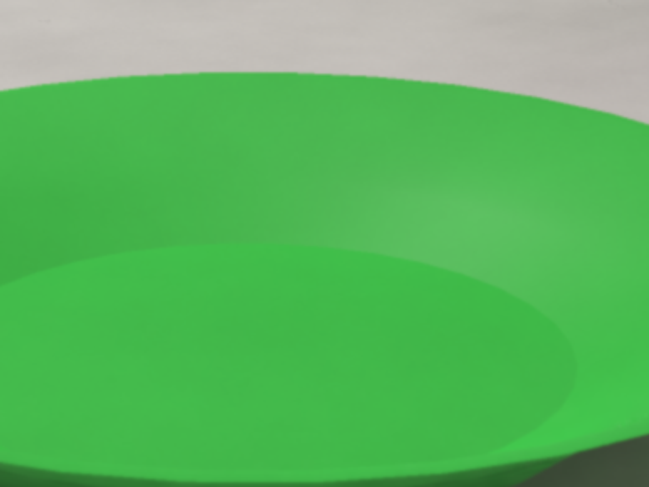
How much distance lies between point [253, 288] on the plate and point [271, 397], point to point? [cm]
4.1

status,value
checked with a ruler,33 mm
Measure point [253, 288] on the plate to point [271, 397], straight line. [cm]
3.3

